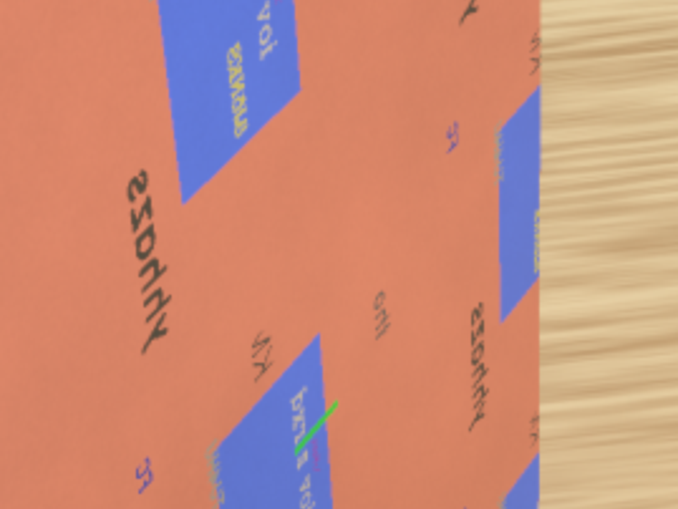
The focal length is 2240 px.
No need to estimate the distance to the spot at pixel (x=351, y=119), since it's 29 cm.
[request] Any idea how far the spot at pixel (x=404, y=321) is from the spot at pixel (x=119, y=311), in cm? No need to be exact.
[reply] roughly 8 cm
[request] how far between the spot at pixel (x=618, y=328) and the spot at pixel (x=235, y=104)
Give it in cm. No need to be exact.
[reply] roughly 21 cm
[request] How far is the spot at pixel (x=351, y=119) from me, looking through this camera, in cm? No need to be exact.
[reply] 29 cm
